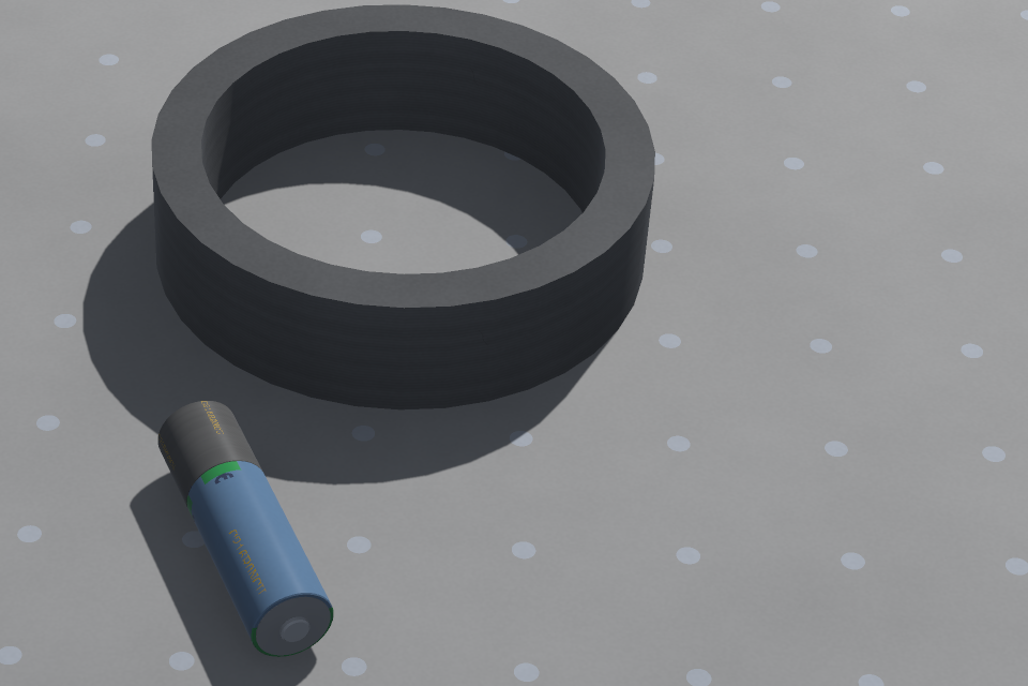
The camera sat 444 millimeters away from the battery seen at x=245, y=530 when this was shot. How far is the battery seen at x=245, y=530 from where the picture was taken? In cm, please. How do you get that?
Distance from the camera ≈ 44.4 cm (given)
No estimate is needed, so the answer is 44.4 cm.
